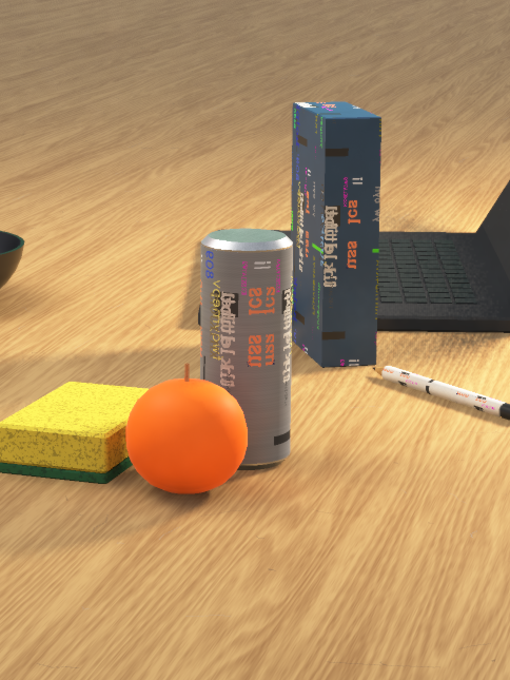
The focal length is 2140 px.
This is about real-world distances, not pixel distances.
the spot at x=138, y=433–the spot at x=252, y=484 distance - 0.08 m
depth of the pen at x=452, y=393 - 1.392 m
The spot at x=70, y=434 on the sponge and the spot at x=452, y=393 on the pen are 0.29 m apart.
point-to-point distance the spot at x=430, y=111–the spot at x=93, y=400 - 1.663 m
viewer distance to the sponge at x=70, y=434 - 1.191 m
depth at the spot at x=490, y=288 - 1.666 m
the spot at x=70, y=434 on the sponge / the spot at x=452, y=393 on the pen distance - 0.29 m
